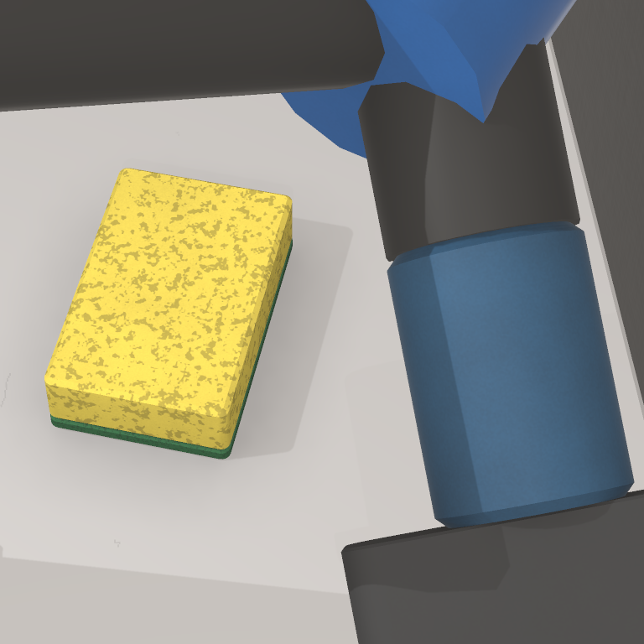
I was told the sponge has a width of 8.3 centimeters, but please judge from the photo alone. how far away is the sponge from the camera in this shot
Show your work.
True span ~ 7.7 cm
Endpoints: (79, 283), (264, 339)
Span in the image = sqrt((264 - 79)**2 + (339 - 283)**2) = 193 px
Focal length ~ 2230 px
Distance = focal length * true span / span in the image = 2230 * 7.7 / 193 = 89.0 cm
